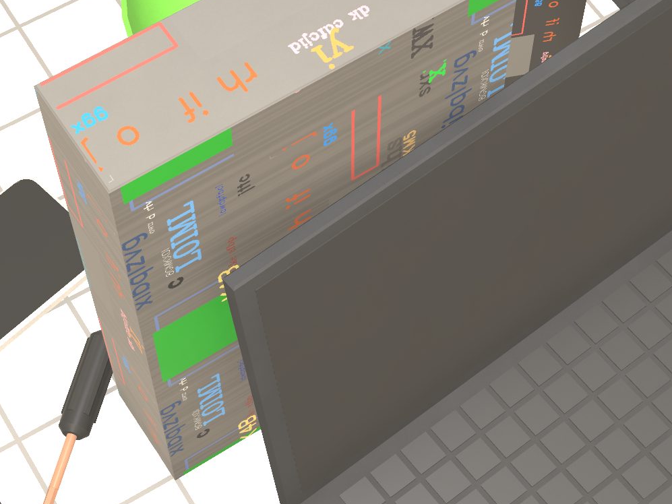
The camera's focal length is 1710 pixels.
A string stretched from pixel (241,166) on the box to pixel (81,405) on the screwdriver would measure 244 millimetres.
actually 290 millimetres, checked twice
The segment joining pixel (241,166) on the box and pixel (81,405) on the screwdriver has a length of 290 millimetres.
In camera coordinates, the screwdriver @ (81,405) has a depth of 1001 millimetres.
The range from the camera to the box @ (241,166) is 763 millimetres.
